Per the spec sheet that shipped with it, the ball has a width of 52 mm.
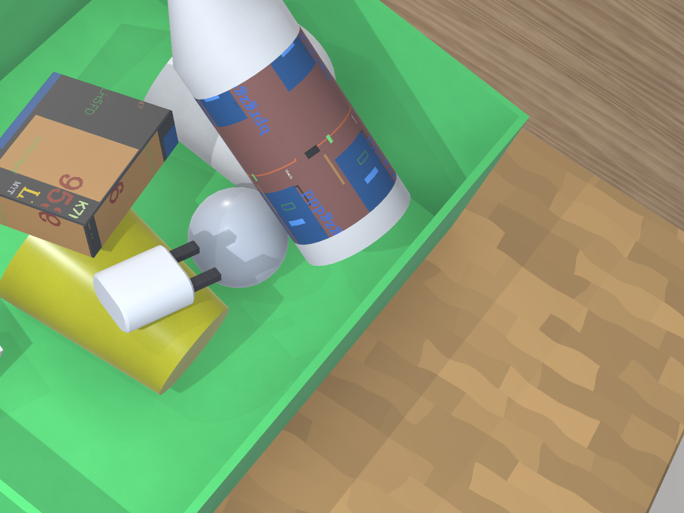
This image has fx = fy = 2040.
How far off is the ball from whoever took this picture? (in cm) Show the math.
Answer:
True size = 5.2 cm (given)
Opposite edges: (197, 265), (273, 213)
Size in the image = sqrt((273 - 197)^2 + (265 - 213)^2) = 92 px
Depth = focal length * true size / size in the image = 2040 * 5.2 / 92 = 115.3 cm
